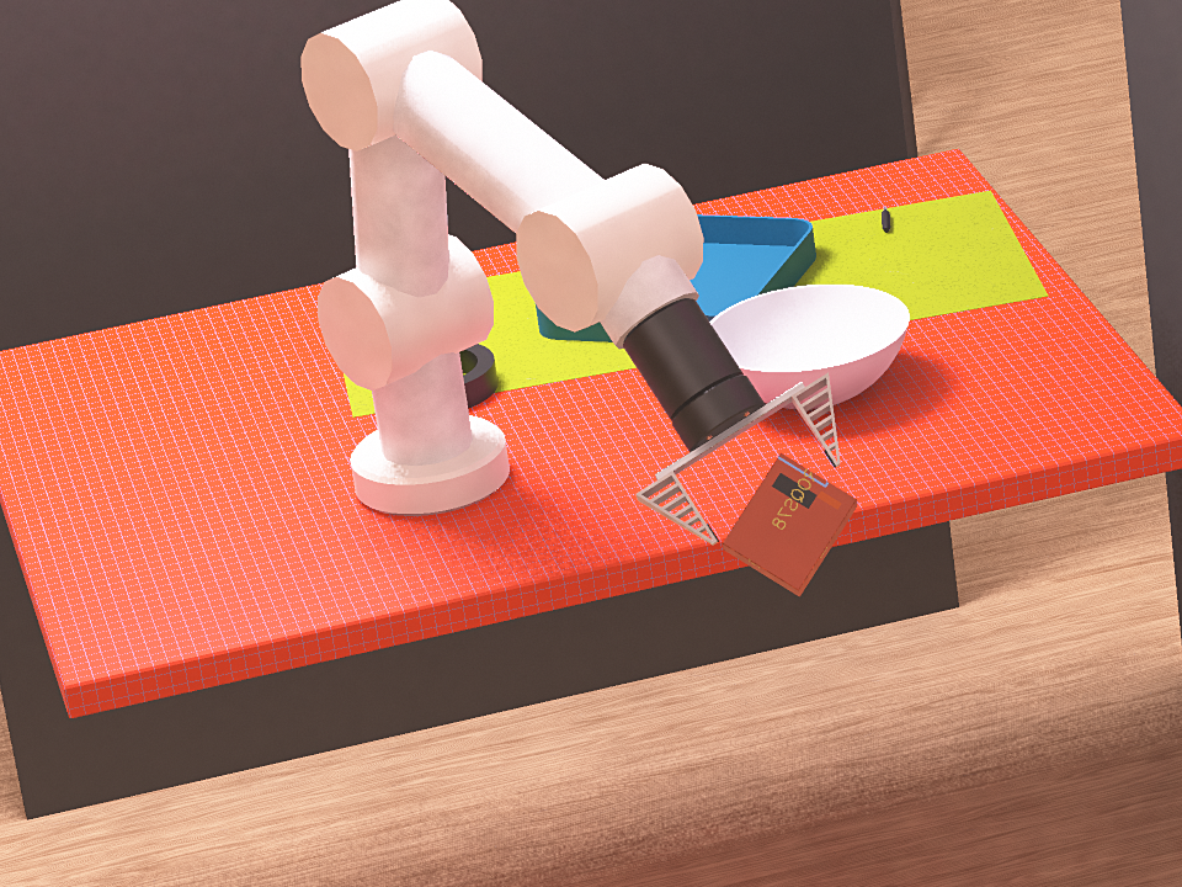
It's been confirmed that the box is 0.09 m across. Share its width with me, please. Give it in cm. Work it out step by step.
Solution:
Physical size = 9.0 cm, as given
Answer: 9.0 cm
